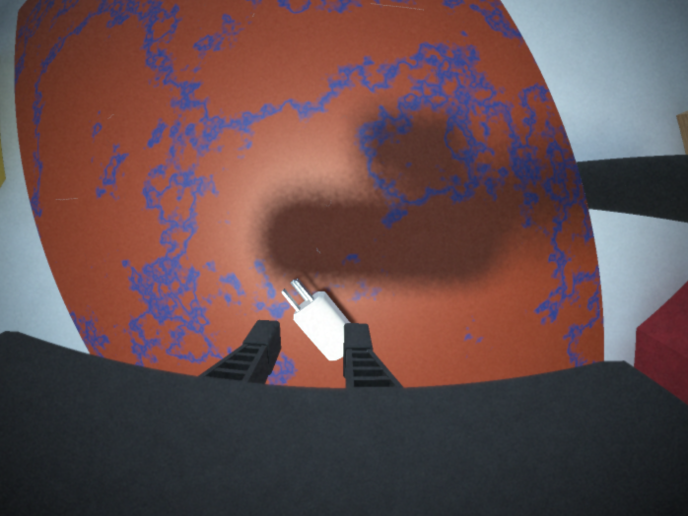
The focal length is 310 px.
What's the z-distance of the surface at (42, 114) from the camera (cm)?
~20 centimeters
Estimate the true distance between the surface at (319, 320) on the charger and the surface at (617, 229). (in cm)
~119 centimeters
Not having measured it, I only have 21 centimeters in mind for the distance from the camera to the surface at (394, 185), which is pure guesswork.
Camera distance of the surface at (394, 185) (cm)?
~22 centimeters
